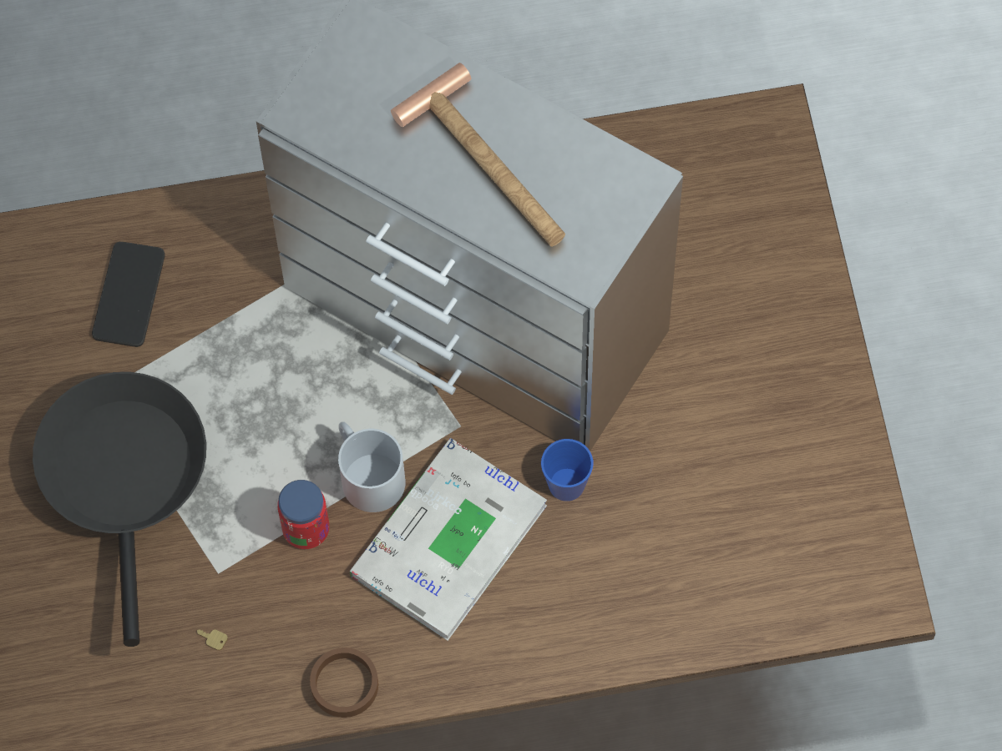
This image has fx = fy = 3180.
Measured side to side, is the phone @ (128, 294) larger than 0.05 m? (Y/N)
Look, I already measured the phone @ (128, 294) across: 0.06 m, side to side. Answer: Y
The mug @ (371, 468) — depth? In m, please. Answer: approx. 3.49 m
